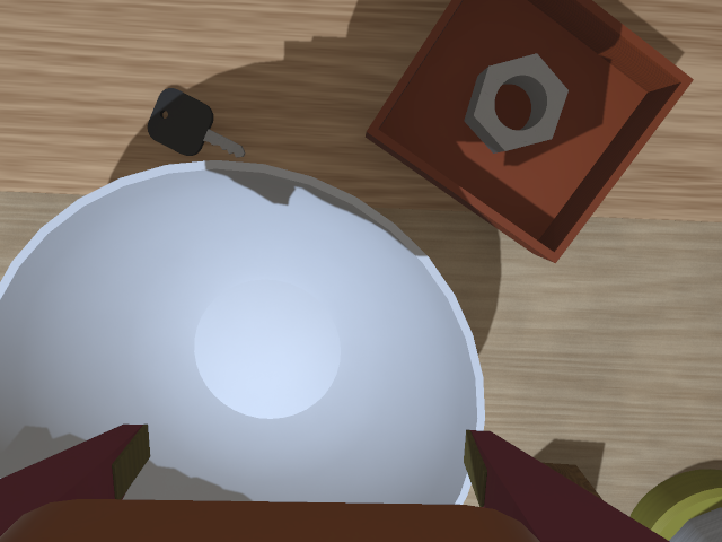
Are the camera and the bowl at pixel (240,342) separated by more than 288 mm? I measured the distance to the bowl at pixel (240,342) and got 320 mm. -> yes
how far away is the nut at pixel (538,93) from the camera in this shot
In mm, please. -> roughly 279 mm
